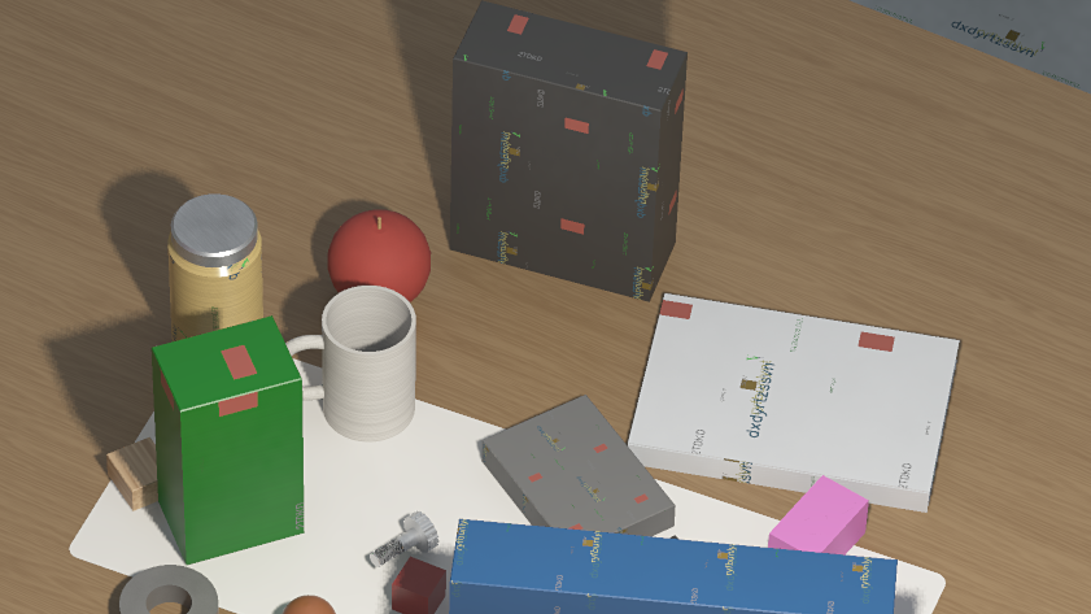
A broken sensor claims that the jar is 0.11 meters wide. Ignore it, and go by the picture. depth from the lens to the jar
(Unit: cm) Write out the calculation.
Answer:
Physical span ≈ 6.5 cm
Opposite edges: (168, 268), (260, 264)
Span in the image = √((260 - 168)² + (268 - 264)²) = 92 px
Focal length ≈ 5380 px
Depth = focal length · physical span / span in the image = 5380 · 6.5 / 92 = 380.1 cm
